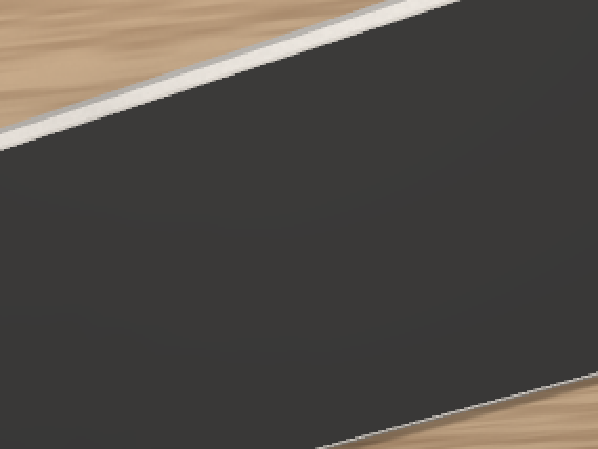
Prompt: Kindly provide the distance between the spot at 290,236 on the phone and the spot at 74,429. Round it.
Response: That's roughly 5 cm.

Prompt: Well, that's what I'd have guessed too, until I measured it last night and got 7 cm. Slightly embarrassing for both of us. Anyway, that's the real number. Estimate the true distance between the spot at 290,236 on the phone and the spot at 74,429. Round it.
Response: It's 7 cm, as stated.

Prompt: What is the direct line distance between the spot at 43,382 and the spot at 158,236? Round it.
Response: Straight line: 5 cm.

